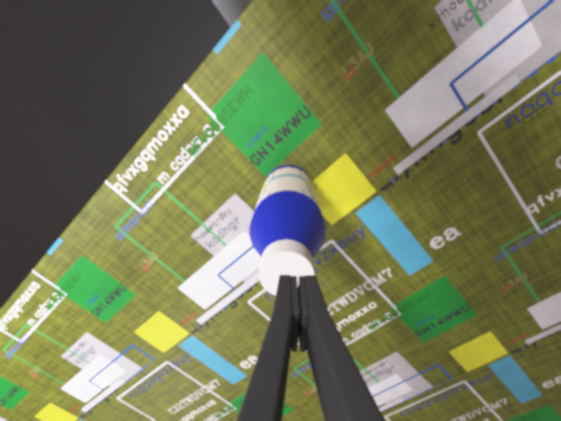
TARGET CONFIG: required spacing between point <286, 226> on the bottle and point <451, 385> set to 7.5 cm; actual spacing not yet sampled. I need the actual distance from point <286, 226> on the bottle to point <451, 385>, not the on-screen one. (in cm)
Roughly 46.2 centimetres.

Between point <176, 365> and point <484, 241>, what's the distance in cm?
Roughly 48.8 centimetres.

